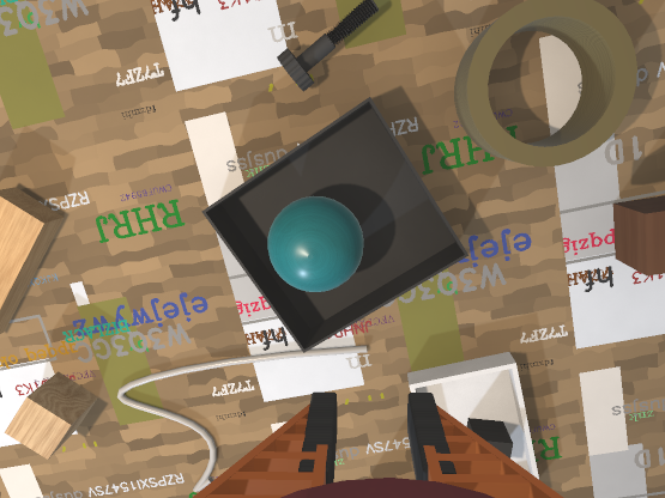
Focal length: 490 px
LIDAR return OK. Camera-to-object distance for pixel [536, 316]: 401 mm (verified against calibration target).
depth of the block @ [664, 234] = 333 mm
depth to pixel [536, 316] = 401 mm
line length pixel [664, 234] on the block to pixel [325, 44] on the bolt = 269 mm
